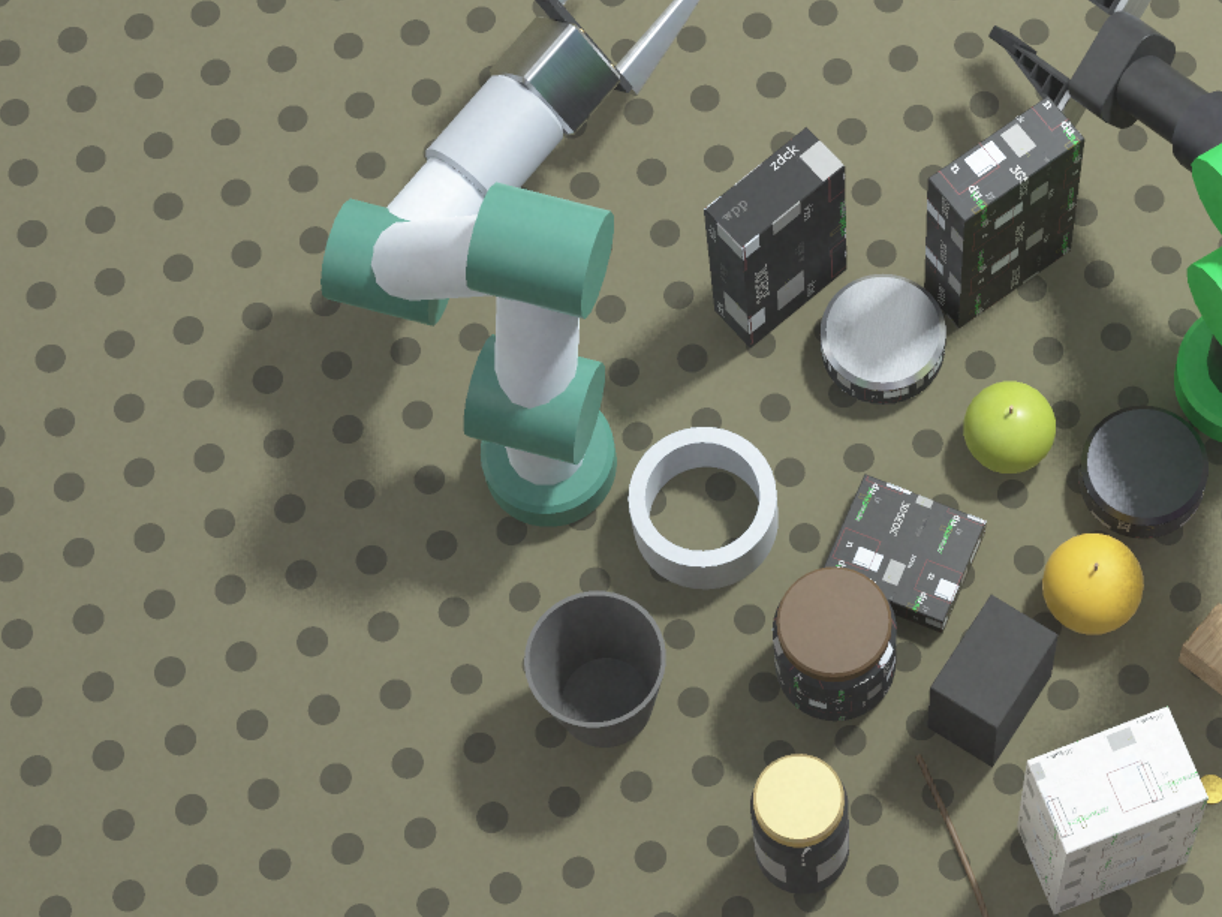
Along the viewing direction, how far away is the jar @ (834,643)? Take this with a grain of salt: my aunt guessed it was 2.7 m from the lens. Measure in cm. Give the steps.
Real span ≈ 7.8 cm
Edge pixels: (773, 643), (896, 643)
Span in pixels = 896 - 773 = 123 px
Focal length ≈ 3590 px
Distance from the camera = focal length * real span / span in pixels = 3590 * 7.8 / 123 = 227.7 cm
